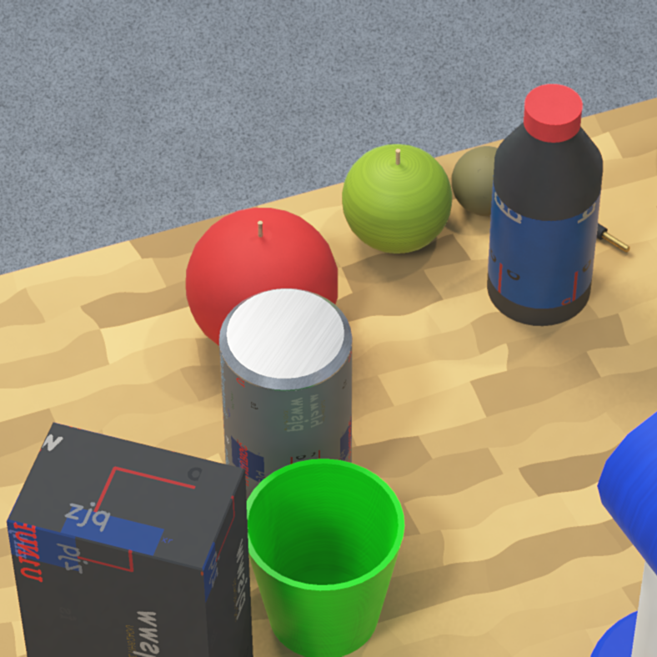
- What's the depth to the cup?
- 1.42 m.
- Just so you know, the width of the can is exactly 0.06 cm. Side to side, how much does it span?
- That 0.06 cm doesn't fit this picture. I'd estimate 0.06 m.
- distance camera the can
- 1.37 m.
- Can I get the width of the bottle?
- 0.06 m.
